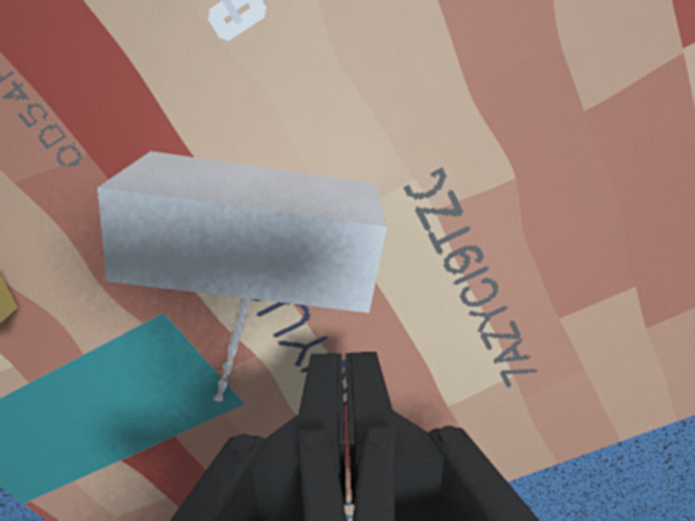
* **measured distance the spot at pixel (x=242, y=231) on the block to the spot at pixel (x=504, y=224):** 3.3 inches.
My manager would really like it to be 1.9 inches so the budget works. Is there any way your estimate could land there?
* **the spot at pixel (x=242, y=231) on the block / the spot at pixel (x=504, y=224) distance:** 3.3 inches.
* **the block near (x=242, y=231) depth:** 4.4 inches.
